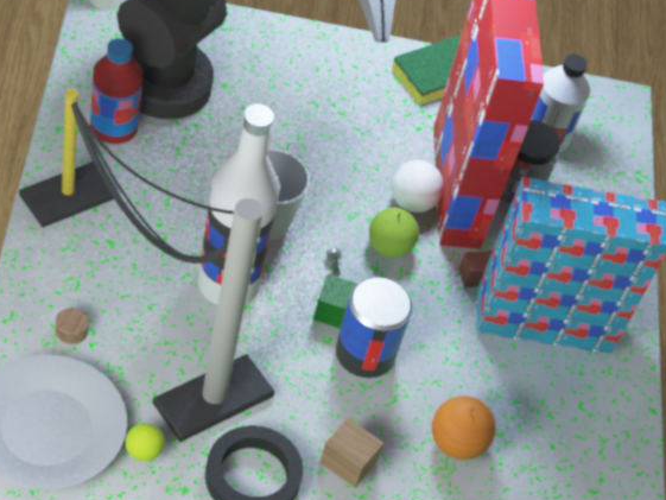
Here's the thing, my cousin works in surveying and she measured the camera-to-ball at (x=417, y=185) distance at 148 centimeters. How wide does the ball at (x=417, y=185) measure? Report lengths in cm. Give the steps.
Distance = 148.0 cm (as stated)
Edge pixels: (392, 186), (442, 186)
Size in pixels = 442 - 392 = 50 px
Focal length ≈ 1590 px
Physical size = distance · size in pixels / focal length = 148.0 · 50 / 1590 = 4.7 cm
